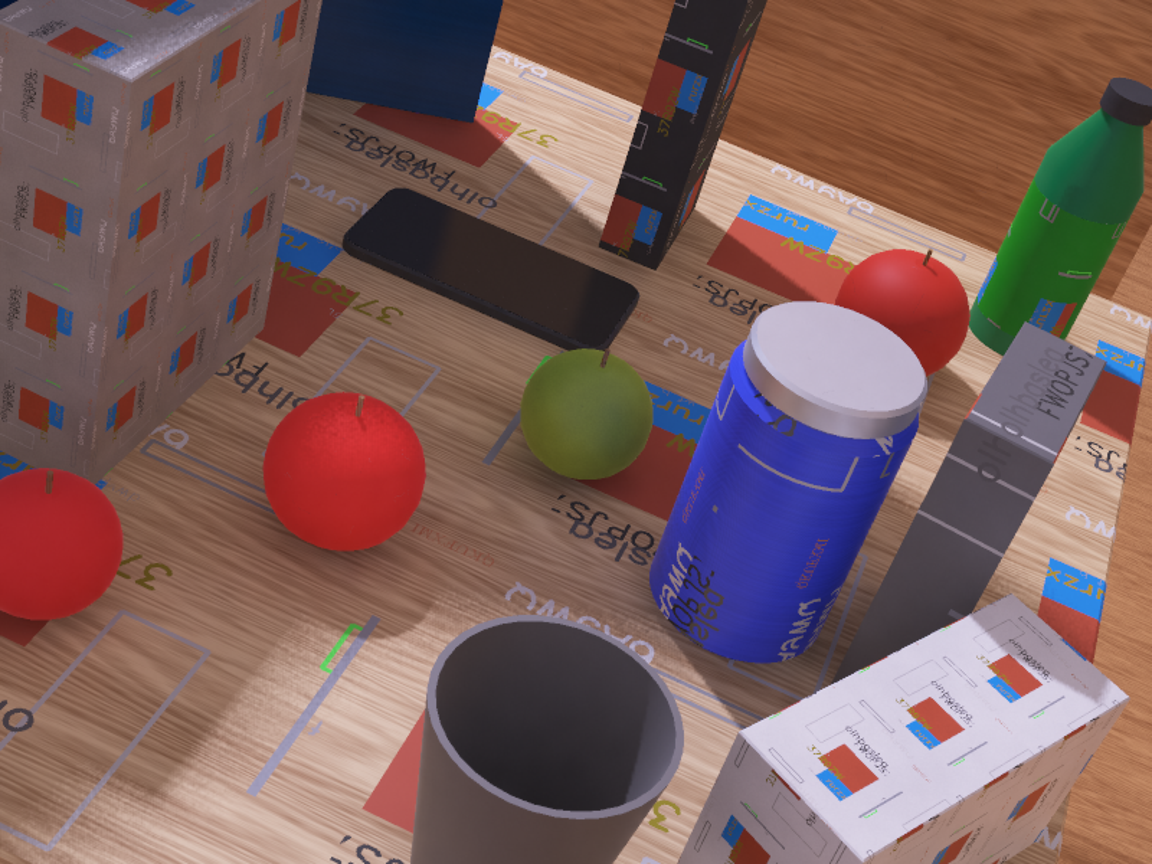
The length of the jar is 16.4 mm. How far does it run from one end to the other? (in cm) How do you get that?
16.4 mm can't be right, so I'll go by the picture.
Distance ≈ 77.3 cm
Endpoints: (704, 648), (862, 314)
Apparent size = √((862 − 704)² + (648 − 314)²) = 369 px
Focal length ≈ 1760 px
Physical size = distance × apparent size ÷ focal length = 77.3 × 369 ÷ 1760 = 16.2 cm
